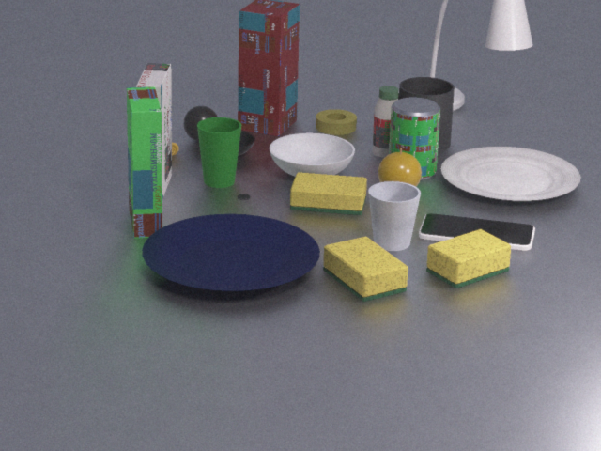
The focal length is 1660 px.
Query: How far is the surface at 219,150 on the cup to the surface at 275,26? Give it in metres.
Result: 0.26 meters
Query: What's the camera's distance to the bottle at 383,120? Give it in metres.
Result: 2.58 meters
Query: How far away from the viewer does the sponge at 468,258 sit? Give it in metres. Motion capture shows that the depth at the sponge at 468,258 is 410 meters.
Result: About 2.19 meters, going by the photo. Is 410 meters a typo?
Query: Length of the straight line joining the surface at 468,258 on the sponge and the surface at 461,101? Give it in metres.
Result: 0.66 meters
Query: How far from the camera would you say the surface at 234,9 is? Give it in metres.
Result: 3.28 meters
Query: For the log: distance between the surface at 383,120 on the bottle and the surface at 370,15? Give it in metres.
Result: 0.74 meters
